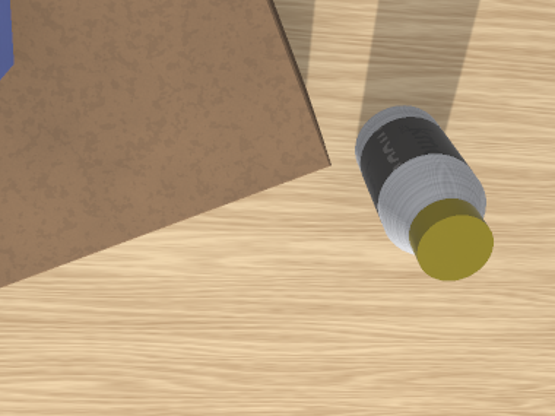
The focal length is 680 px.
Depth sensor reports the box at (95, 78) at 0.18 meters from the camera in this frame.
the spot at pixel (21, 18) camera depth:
0.17 meters.
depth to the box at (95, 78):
0.18 meters.
